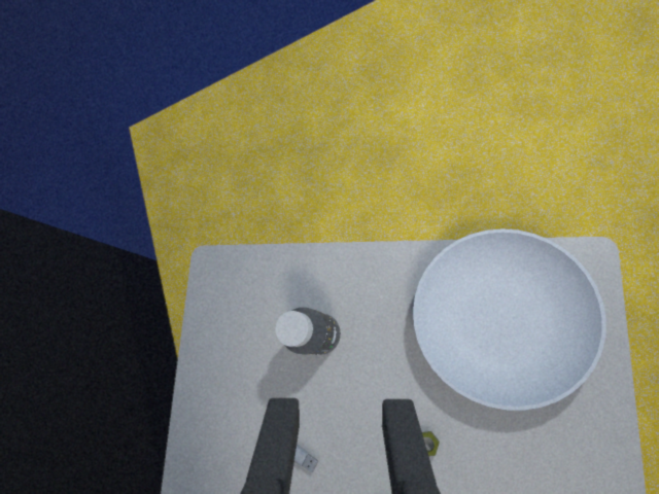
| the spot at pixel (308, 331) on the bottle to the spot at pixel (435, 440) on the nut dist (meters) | 0.15 |
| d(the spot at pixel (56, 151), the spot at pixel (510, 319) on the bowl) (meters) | 1.59 |
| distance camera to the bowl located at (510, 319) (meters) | 0.4 |
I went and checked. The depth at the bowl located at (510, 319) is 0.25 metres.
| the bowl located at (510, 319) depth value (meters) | 0.25 |
